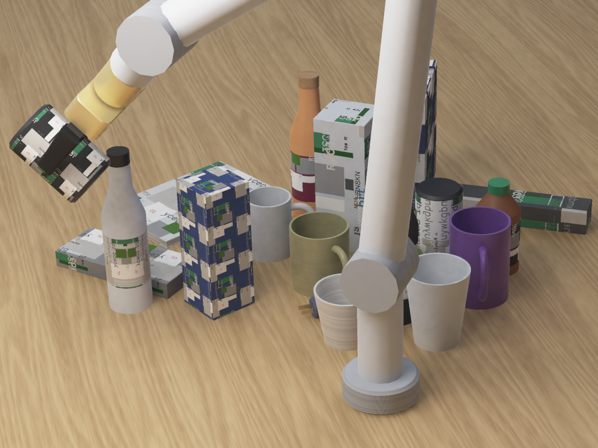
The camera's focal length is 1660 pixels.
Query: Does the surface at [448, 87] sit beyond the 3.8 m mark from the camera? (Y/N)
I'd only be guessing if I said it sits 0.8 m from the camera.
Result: N
